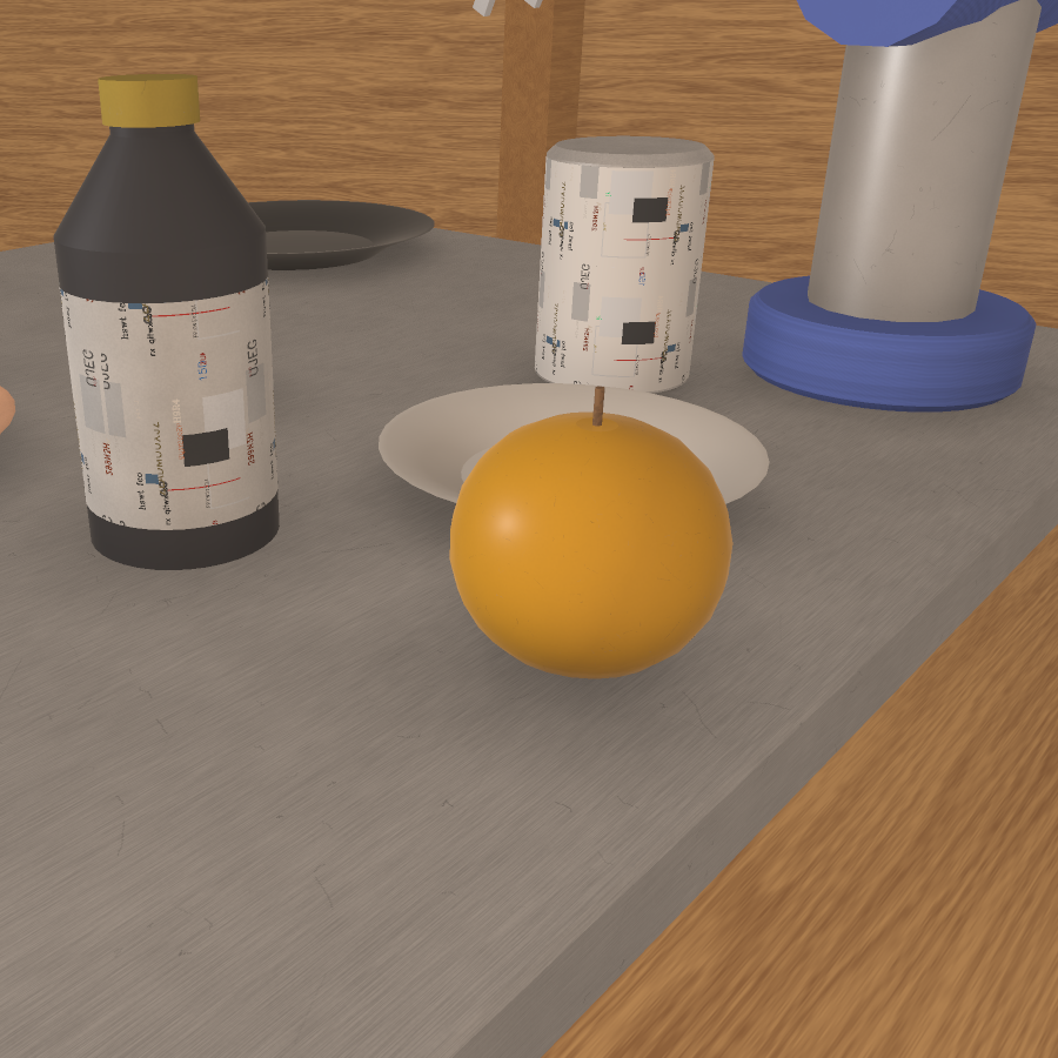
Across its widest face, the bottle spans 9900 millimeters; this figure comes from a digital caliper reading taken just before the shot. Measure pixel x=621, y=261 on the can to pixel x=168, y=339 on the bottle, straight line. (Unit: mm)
239 millimeters
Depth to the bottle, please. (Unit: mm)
About 352 millimeters from the camera.
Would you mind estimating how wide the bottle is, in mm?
Roughly 65 millimeters. The 9900 millimeters figure must have the wrong number or unit.
